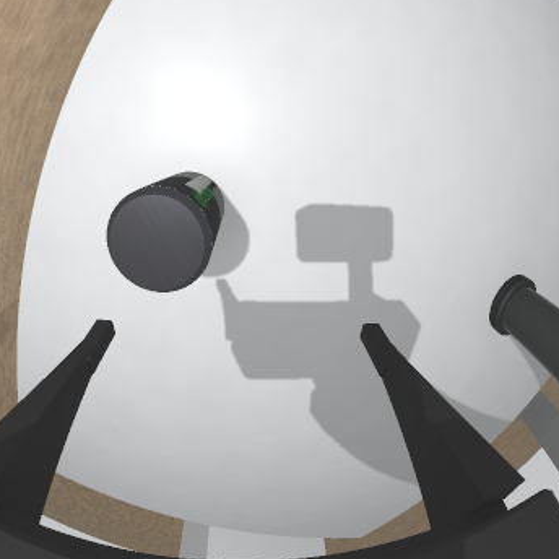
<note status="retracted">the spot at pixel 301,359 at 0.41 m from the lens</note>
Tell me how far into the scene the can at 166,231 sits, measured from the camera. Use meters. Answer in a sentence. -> It's 0.163 m away.
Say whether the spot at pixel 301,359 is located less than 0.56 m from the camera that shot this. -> yes
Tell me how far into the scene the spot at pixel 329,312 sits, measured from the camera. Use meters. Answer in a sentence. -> I'd say 0.339 m.
